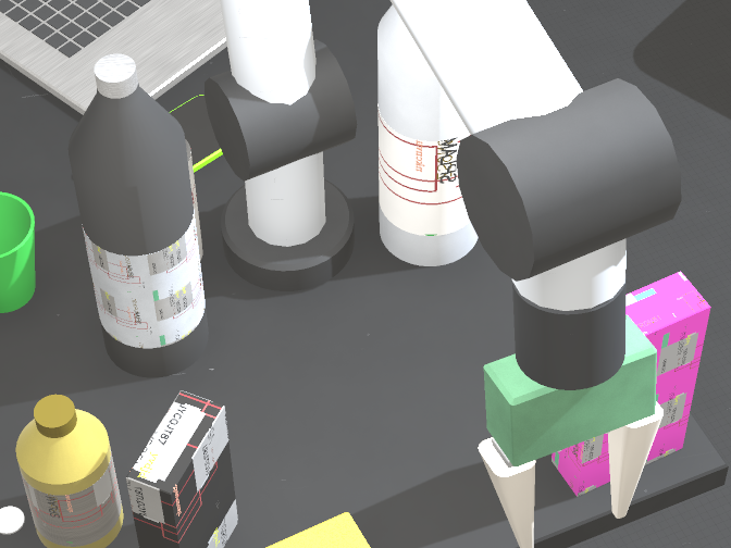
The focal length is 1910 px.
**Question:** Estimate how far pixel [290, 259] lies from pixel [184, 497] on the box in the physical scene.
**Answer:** 0.32 m.

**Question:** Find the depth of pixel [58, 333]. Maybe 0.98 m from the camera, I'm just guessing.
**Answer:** 1.61 m.

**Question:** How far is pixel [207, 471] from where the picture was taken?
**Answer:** 1.38 m.

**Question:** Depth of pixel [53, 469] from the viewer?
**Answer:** 1.39 m.

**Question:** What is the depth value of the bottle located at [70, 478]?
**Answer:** 1.39 m.

